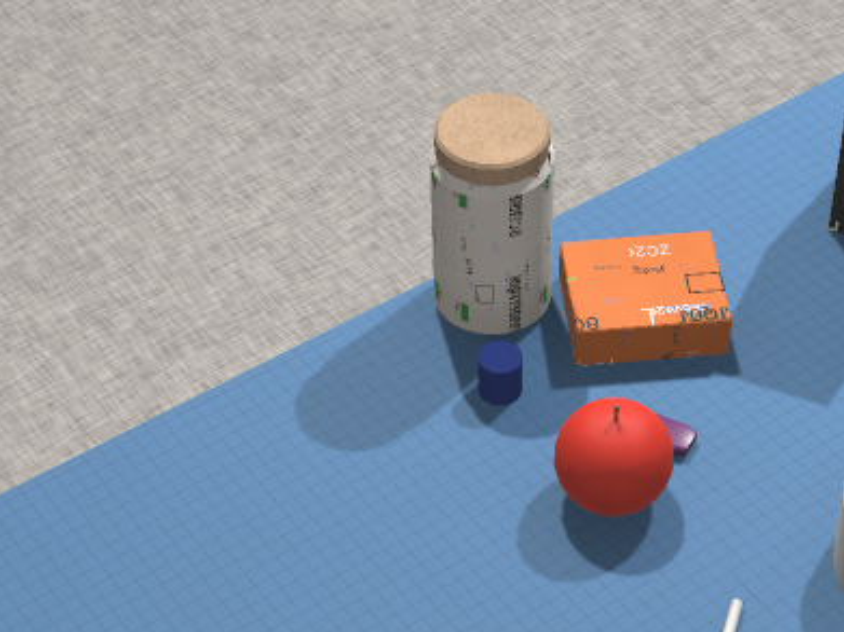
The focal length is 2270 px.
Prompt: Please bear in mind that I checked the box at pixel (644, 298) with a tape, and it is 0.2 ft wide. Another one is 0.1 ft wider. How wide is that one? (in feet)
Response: 0.3

